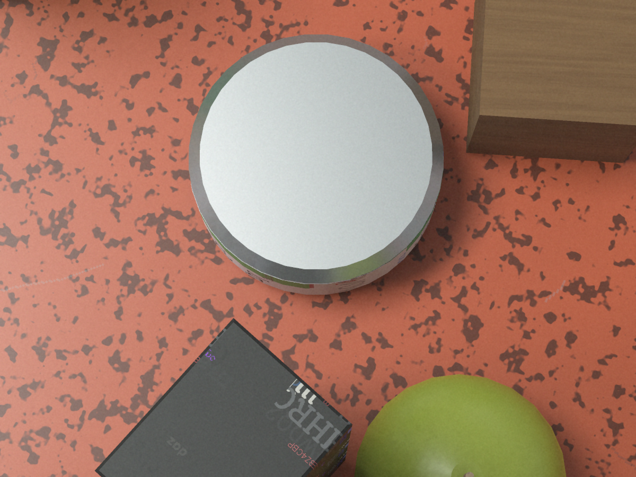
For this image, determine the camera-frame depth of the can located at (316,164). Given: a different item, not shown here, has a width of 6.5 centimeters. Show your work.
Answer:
Real size ≈ 8.4 cm
Edge pixels: (188, 164), (443, 164)
Apparent size = 443 − 188 = 255 px
Focal length ≈ 1720 px
Distance = focal length × real size / apparent size = 1720 × 8.4 / 255 = 56.7 cm
